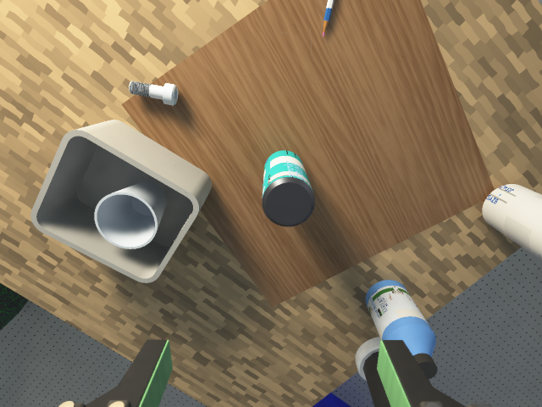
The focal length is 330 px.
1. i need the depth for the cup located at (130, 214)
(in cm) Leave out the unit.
45.1
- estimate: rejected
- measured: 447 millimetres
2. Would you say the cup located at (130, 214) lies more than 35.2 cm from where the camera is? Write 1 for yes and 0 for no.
1
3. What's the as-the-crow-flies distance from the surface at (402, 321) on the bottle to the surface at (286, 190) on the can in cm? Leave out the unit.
25.2
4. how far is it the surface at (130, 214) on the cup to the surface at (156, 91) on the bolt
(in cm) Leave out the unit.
16.7
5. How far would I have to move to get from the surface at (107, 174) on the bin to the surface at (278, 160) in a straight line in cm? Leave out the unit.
23.8
